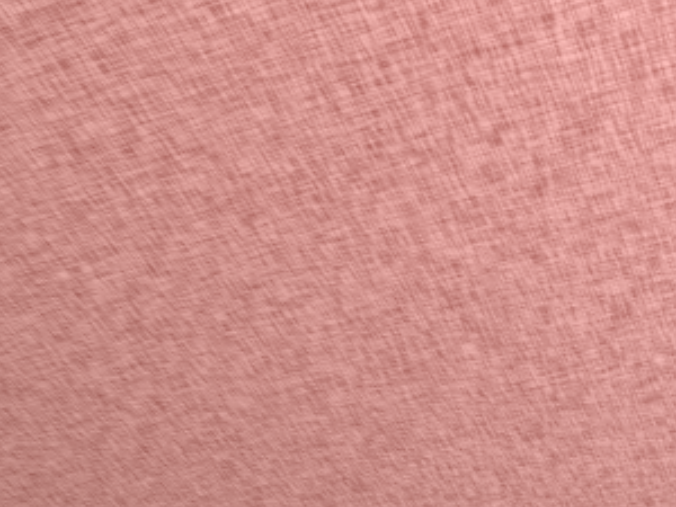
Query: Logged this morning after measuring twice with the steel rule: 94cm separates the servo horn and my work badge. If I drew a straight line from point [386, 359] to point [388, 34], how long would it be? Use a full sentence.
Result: A string stretched from point [386, 359] to point [388, 34] would measure 22cm.
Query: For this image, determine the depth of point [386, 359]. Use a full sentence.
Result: Point [386, 359] sits 66cm from the camera.
